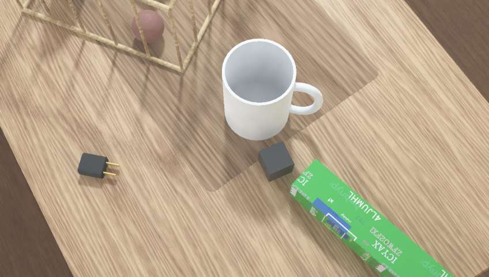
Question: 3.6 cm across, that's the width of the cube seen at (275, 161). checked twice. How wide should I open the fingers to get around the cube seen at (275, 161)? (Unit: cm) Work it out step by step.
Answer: Physical size ≈ 3.6 cm (as stated)
No estimate is needed, so the answer is 3.6 cm.
